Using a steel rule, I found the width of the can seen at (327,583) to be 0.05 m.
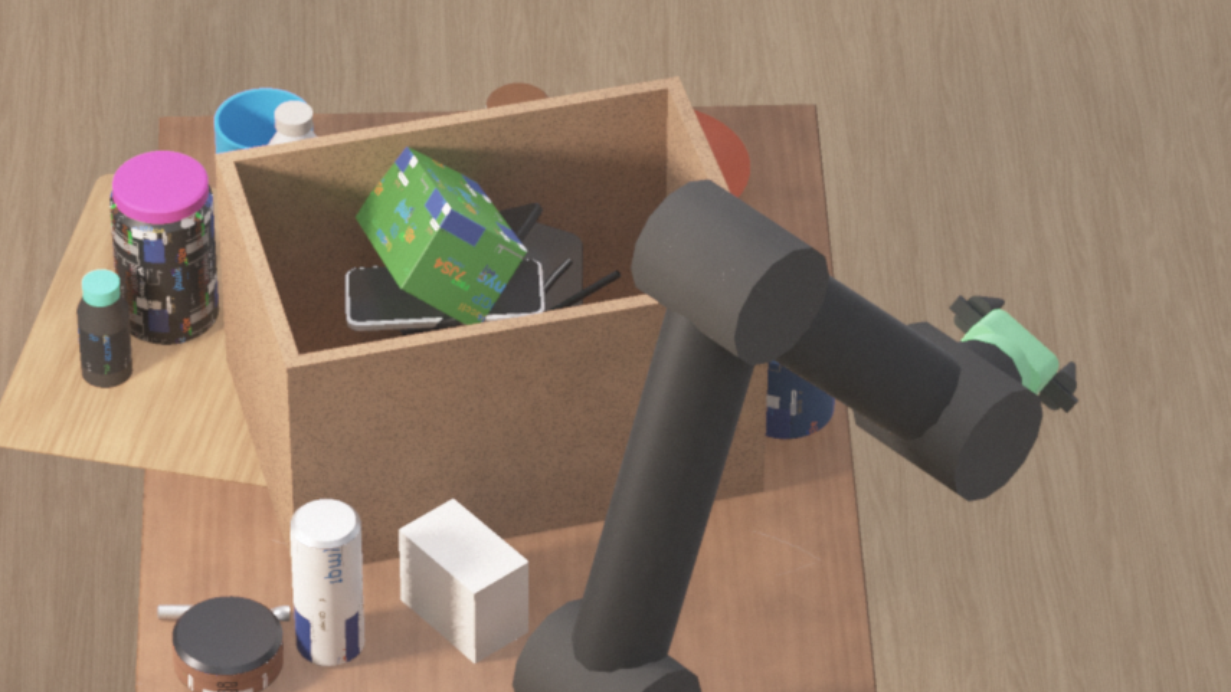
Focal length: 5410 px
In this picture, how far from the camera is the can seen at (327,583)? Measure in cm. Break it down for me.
True span ≈ 5.0 cm (from the question)
Opposite edges: (294, 583), (361, 581)
Span in the image = √((361 - 294)² + (583 - 581)²) = 67 px
Distance = focal length × true span / span in the image = 5410 × 5.0 / 67 = 403.7 cm
